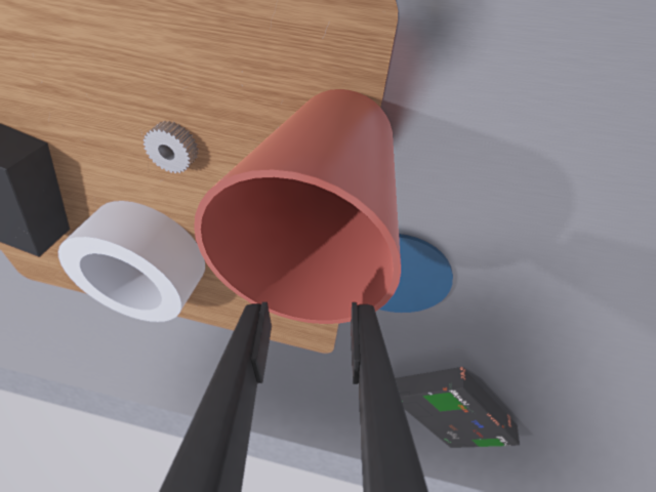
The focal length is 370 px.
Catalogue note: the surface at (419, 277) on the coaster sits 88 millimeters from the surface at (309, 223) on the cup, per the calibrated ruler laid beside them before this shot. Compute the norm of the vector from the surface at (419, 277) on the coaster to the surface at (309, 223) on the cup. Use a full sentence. As the crow flies, the surface at (419, 277) on the coaster to the surface at (309, 223) on the cup is 88 millimeters.
